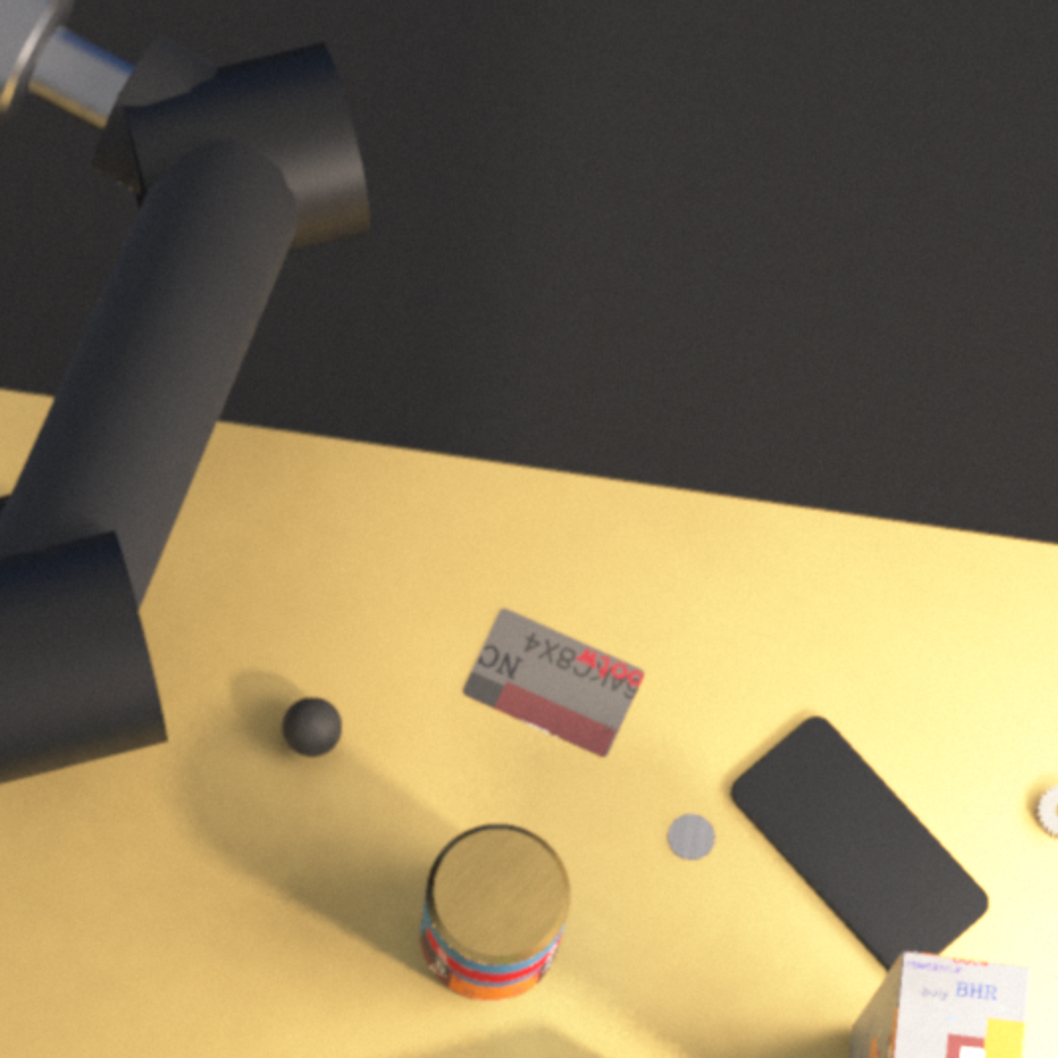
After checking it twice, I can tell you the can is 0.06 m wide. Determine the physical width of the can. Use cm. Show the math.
True size = 6.0 cm (as stated)
Answer: 6.0 cm
